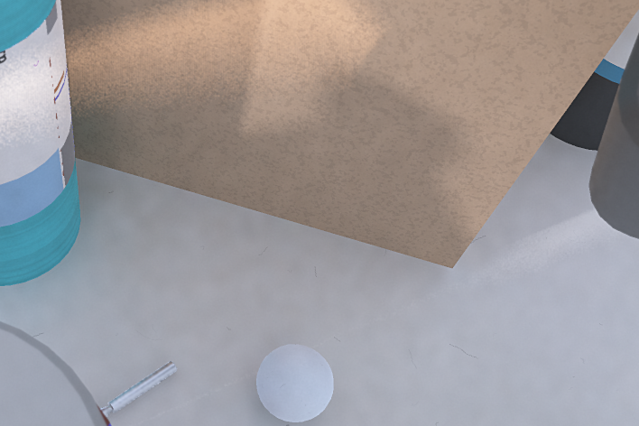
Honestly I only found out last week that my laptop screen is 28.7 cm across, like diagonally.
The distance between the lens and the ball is 25 cm.
